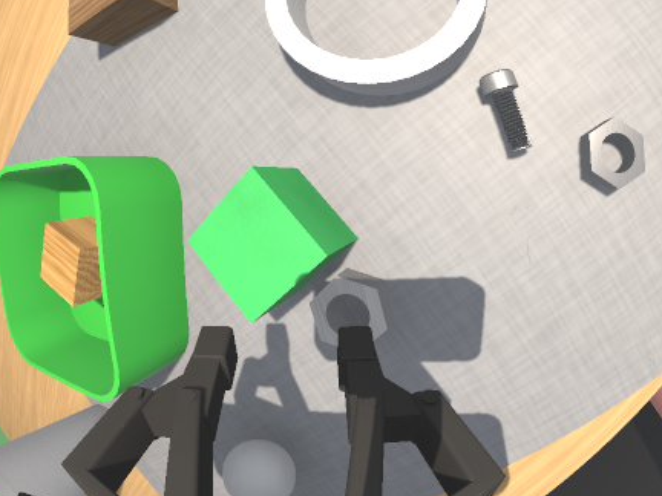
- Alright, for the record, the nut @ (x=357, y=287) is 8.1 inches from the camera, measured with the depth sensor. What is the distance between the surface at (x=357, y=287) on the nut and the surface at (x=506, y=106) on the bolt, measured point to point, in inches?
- Around 4.7 inches
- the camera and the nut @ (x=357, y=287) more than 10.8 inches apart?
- No
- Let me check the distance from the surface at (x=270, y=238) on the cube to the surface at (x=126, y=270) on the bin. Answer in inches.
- Around 3.9 inches
